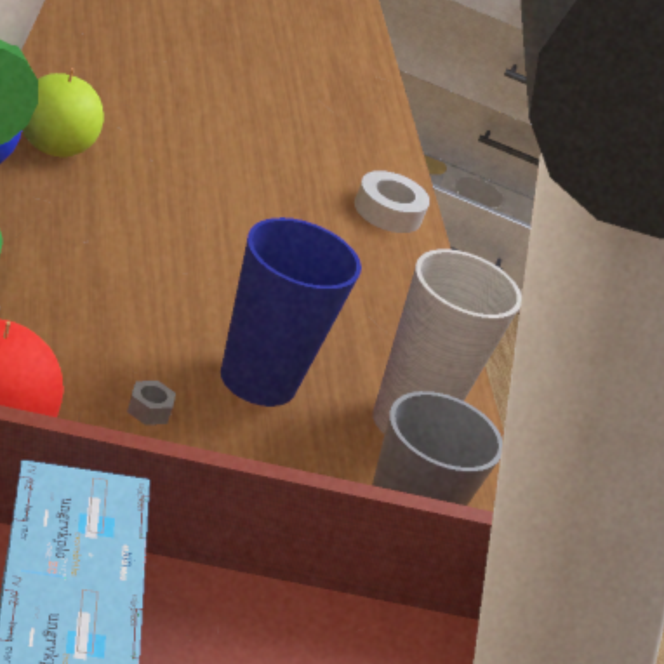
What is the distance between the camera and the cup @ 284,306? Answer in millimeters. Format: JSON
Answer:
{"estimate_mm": 1080}
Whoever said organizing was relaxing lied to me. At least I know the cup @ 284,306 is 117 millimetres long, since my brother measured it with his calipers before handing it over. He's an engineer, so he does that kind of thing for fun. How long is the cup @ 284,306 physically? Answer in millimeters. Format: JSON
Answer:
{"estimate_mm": 117}
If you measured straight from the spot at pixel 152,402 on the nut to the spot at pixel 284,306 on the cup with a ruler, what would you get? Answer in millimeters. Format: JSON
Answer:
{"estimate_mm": 103}
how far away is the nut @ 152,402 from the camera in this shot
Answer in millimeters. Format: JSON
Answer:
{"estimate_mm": 1107}
